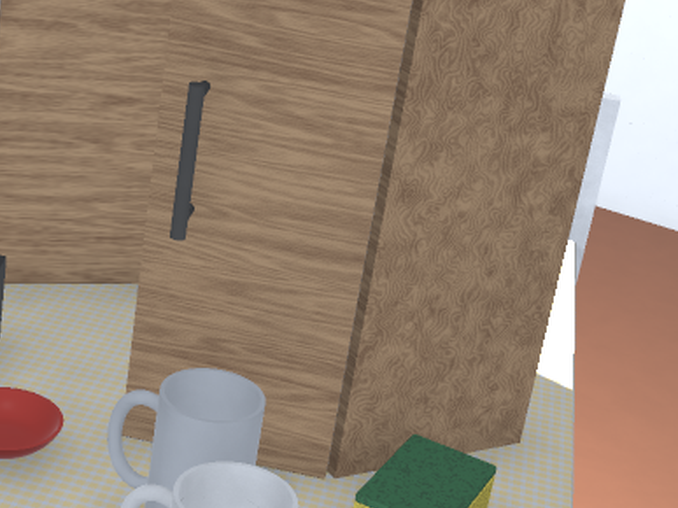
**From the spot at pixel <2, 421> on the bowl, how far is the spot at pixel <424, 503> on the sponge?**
319mm

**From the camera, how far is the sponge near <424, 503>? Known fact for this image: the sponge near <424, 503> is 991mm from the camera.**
991mm

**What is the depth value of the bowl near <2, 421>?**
1062mm

